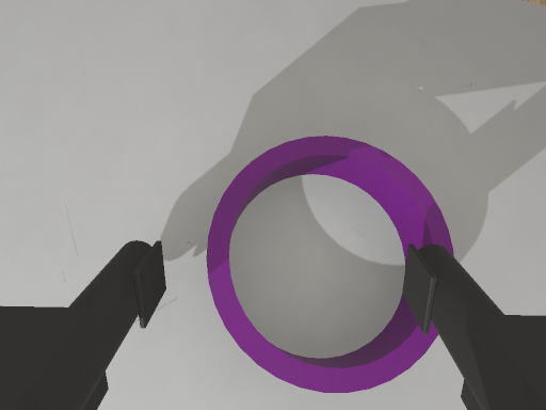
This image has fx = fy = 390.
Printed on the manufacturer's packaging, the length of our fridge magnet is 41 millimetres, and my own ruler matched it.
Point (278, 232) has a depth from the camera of 164 millimetres.
